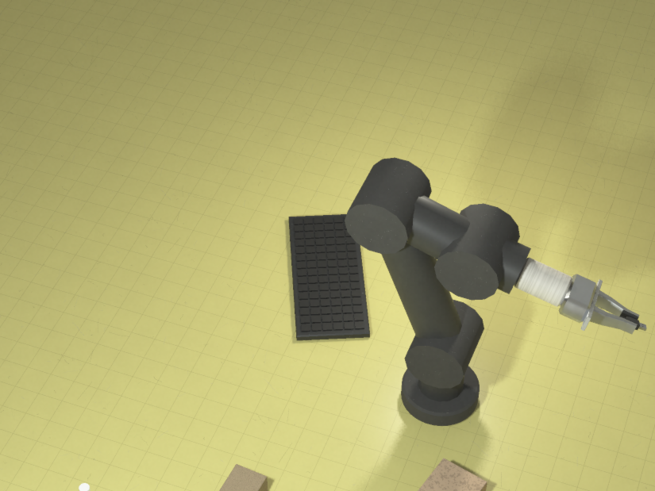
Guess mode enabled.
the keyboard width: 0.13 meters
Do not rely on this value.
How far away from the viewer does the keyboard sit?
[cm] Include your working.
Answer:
Actual span ≈ 12.9 cm
Endpoints: (292, 279), (363, 274)
Span in the image = √((363 - 292)² + (279 - 274)²) = 71 px
Focal length ≈ 1420 px
Distance = focal length · actual span / span in the image = 1420 · 12.9 / 71 = 258.0 cm
